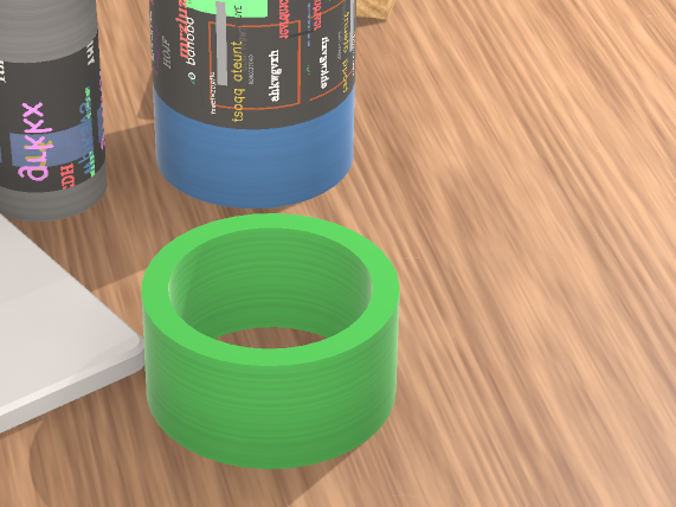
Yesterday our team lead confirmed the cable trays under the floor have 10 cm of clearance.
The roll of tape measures 9.3 cm across.
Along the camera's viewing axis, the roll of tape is 77.9 cm out.
